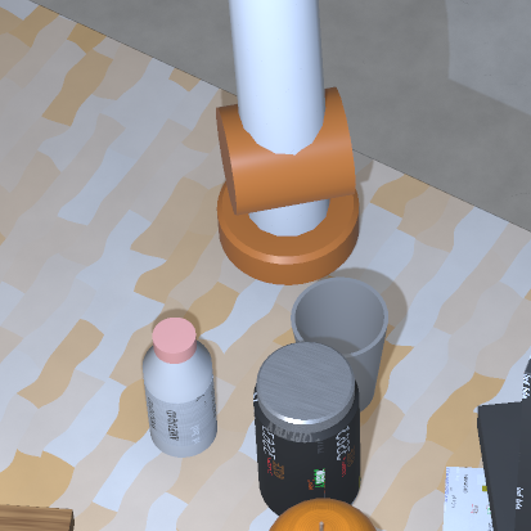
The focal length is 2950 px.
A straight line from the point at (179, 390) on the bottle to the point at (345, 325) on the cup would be 0.15 m long.
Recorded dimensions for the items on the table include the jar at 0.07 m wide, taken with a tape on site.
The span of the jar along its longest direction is 0.11 m.
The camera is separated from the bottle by 2.02 m.
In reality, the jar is 0.07 m wide.
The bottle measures 0.05 m across.
